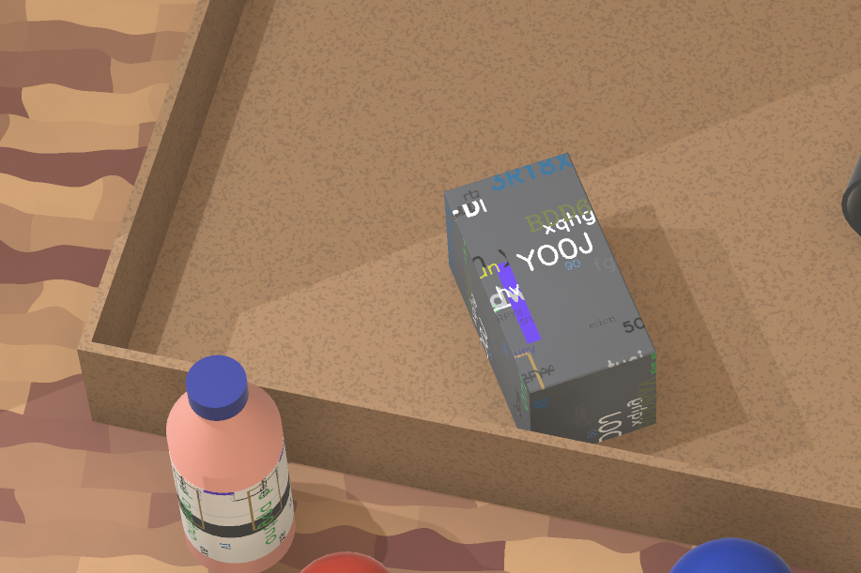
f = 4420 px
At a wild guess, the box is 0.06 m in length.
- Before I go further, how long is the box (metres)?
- Approximately 0.15 m.
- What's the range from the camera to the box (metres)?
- It's 2.27 m away.
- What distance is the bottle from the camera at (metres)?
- It's about 2.19 m away.
